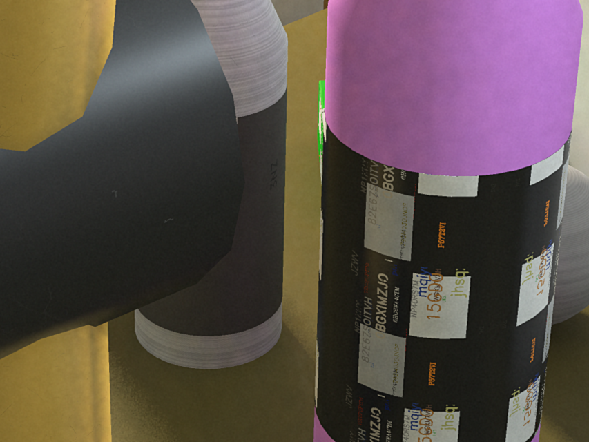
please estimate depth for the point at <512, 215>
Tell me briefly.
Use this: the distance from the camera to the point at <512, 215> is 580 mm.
The depth is 580 mm.
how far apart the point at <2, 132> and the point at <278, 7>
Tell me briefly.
It comes to 2062 mm.
